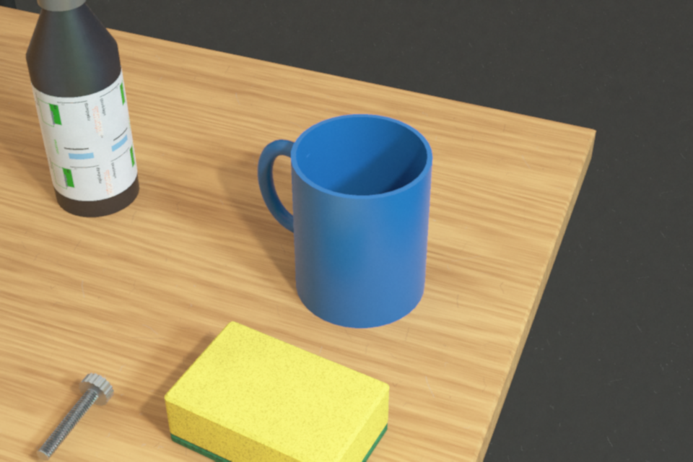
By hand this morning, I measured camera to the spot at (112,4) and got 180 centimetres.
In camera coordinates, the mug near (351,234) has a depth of 47.5 centimetres.
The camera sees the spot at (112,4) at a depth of 180 centimetres.
